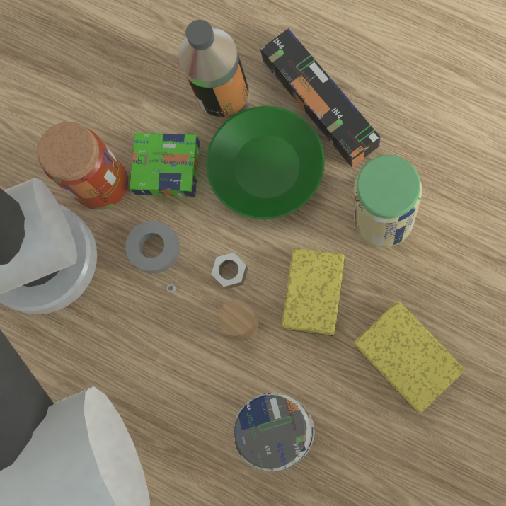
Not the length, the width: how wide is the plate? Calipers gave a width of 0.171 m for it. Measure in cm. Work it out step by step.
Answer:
Physical span = 17.1 cm (given)
So the width is 17.1 cm.
